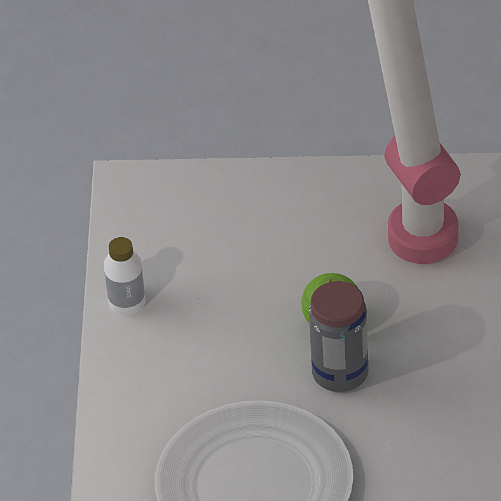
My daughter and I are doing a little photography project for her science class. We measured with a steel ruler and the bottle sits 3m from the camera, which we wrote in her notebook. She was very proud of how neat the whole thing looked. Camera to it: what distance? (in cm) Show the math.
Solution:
Depth = 300.0 cm, as given
So the depth is 300.0 cm.
